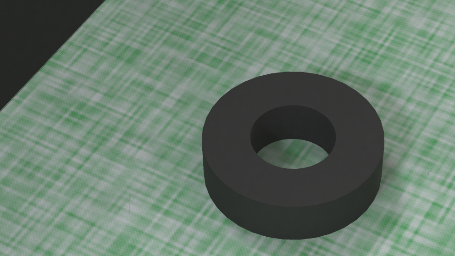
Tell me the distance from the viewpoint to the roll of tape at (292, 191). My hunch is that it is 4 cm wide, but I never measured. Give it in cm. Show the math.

Actual size ≈ 6.6 cm
Endpoints: (202, 155), (383, 155)
Size in pixels = 383 - 202 = 181 px
Focal length ≈ 1390 px
Depth = focal length · actual size / size in pixels = 1390 · 6.6 / 181 = 50.7 cm
